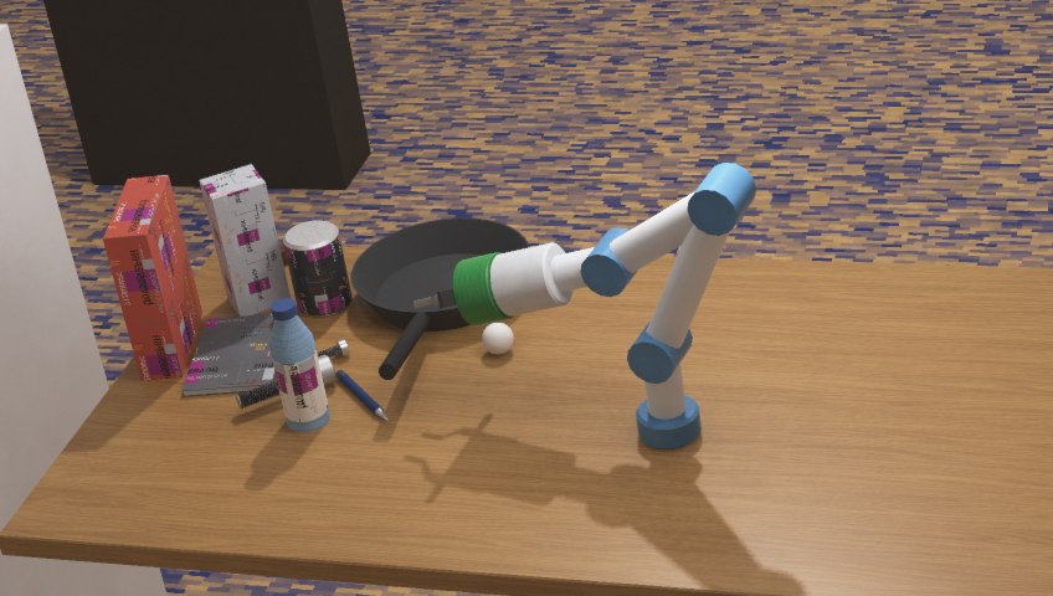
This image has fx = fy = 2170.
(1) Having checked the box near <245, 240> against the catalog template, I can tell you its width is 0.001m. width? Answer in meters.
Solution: I think there's been a mix-up: it looks like 0.08m, not 0.001m.
